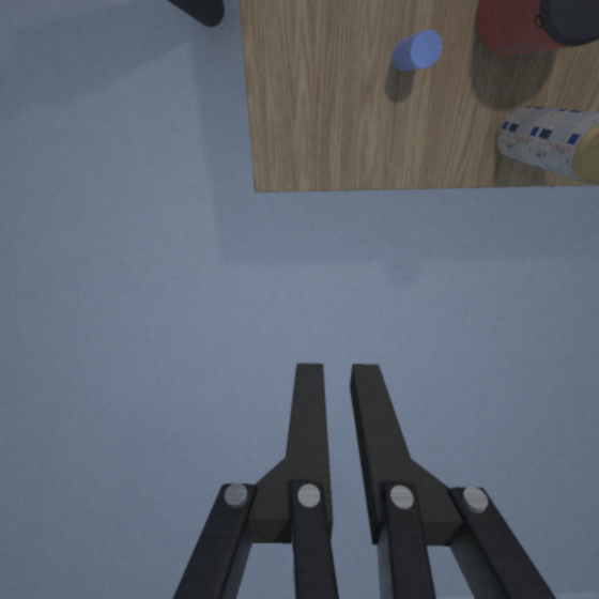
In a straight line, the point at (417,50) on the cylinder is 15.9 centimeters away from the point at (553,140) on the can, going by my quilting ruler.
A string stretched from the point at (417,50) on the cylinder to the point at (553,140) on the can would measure 15.9 centimeters.
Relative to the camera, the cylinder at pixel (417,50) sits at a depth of 33.5 centimeters.
